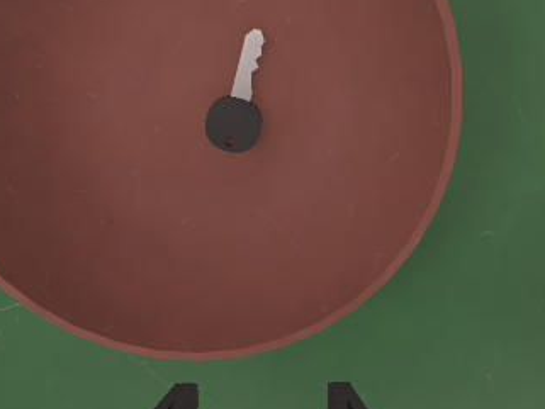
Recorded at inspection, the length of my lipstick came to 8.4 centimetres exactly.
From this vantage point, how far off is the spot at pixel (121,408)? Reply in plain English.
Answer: The spot at pixel (121,408) is at a depth of 26.2 centimetres.
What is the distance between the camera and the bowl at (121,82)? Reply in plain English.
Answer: Measured from the camera, the bowl at (121,82) is 21.3 centimetres away.
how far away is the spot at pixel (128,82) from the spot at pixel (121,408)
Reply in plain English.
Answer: Taking depth into account, the spot at pixel (121,408) and the spot at pixel (128,82) are 14.1 centimetres apart.
